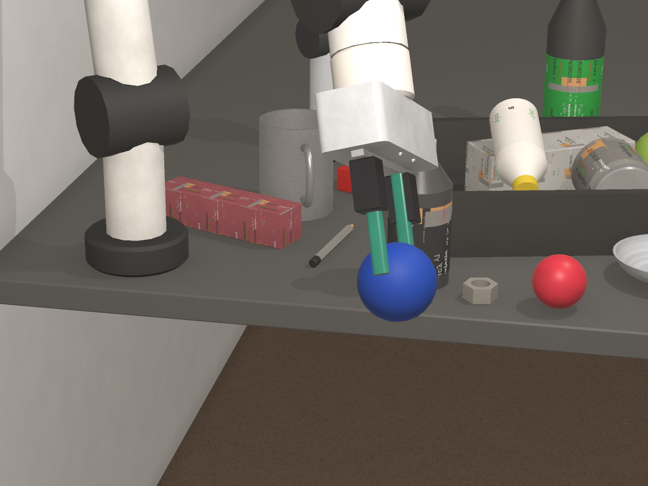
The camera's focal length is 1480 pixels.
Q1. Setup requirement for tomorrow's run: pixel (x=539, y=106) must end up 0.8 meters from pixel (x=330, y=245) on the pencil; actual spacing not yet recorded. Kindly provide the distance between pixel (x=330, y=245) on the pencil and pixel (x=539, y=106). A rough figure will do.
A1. Somewhere around 0.7 meters.

